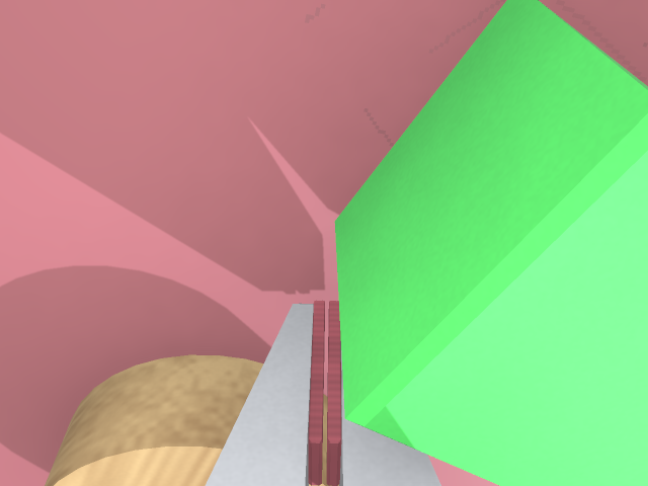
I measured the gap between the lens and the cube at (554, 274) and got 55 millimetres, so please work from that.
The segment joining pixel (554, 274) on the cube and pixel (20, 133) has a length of 77 millimetres.
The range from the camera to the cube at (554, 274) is 55 millimetres.
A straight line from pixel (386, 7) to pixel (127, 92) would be 38 millimetres long.
